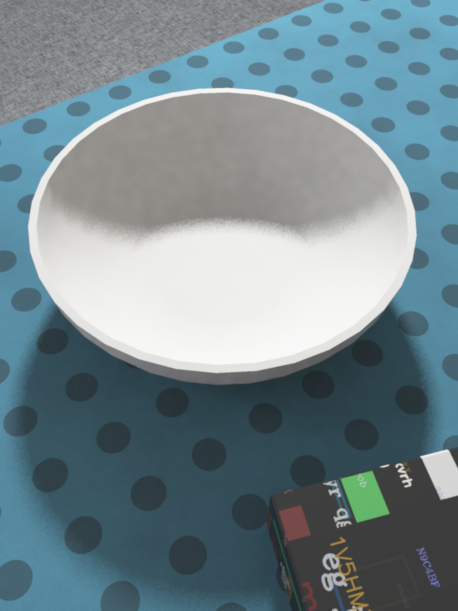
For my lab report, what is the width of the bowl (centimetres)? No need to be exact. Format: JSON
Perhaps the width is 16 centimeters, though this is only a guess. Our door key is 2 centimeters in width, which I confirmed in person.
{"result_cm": 14}
